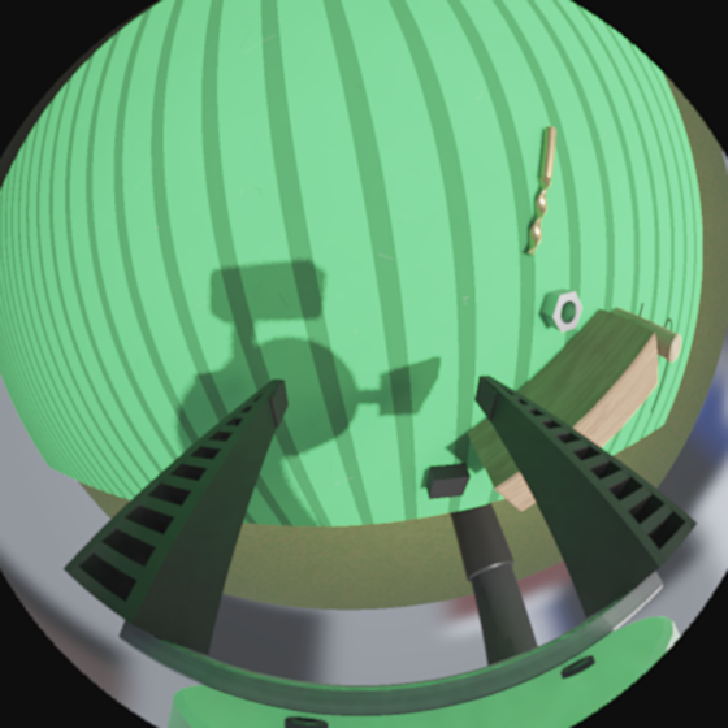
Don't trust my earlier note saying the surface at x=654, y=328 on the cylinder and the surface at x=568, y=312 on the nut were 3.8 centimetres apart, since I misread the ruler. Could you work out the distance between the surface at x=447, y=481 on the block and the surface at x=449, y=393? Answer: 7.7 centimetres
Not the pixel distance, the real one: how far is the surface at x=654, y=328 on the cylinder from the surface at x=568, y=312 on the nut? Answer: 7.6 centimetres
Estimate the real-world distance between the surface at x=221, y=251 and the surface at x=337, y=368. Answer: 10.5 centimetres
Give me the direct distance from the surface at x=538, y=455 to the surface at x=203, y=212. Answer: 20.6 centimetres
